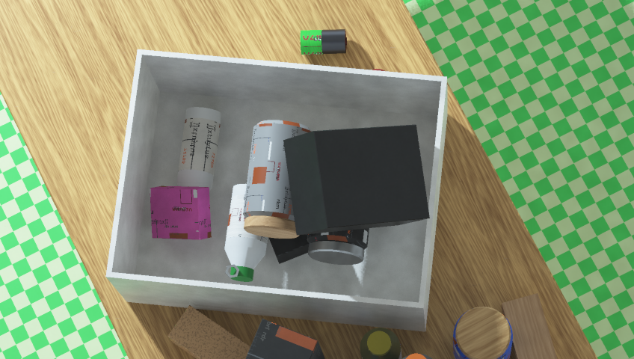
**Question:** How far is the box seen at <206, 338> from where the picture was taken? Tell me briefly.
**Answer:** Looks like 2.67 metres.

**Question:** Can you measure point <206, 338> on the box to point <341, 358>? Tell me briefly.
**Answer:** approx 0.18 metres

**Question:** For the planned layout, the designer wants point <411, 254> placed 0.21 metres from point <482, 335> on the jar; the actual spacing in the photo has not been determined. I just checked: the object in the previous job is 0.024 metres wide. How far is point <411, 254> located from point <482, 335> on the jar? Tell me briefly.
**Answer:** Estimated: 0.2 metres.

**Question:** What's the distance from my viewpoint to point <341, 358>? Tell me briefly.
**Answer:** Roughly 2.7 metres from the viewpoint.

